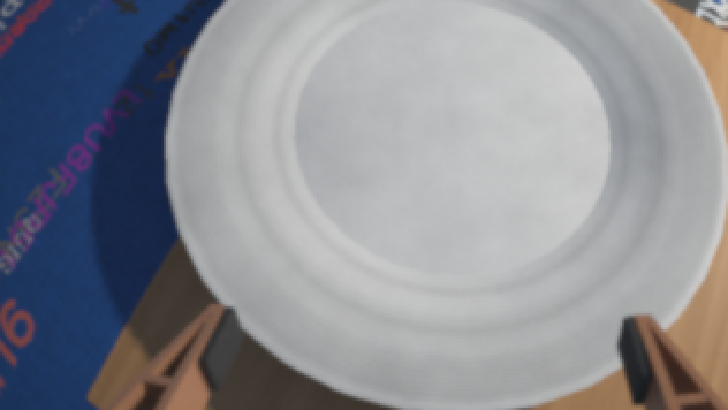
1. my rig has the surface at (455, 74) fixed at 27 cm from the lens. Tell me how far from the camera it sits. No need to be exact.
27 cm
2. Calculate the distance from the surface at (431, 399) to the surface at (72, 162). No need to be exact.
22 cm
